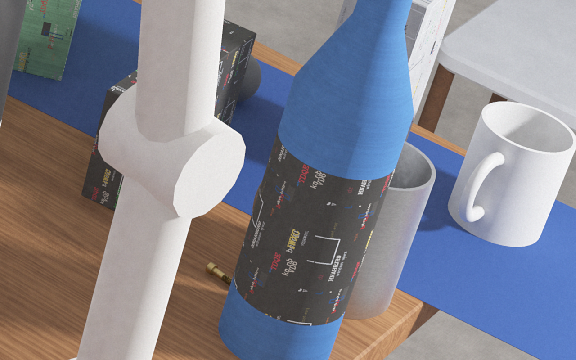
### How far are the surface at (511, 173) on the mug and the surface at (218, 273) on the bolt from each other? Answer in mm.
about 253 mm

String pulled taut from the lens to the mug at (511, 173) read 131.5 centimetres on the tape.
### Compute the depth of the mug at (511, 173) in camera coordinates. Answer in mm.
1315 mm

